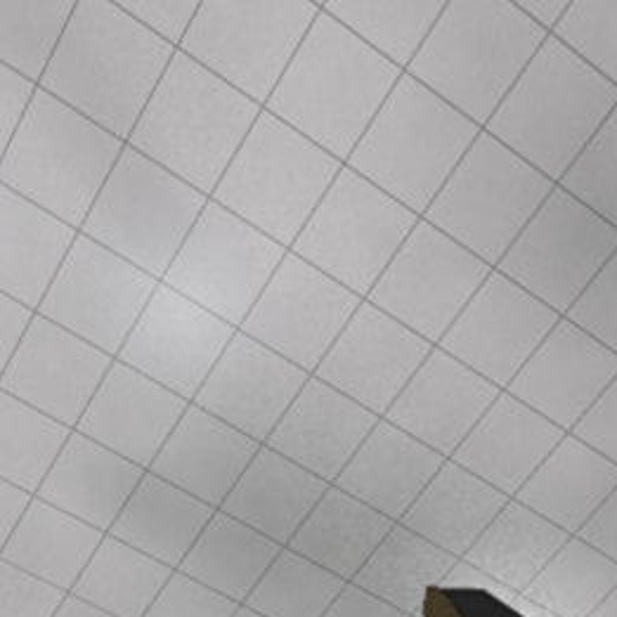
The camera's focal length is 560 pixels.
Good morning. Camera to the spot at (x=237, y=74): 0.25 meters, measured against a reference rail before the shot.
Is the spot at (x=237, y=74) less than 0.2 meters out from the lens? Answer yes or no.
No
